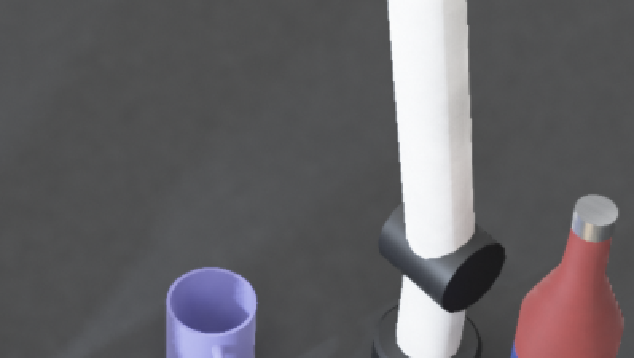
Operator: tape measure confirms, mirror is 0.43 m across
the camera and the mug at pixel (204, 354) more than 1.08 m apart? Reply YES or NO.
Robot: YES.
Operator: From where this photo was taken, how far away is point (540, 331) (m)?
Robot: It's roughly 1.44 m from the lens.
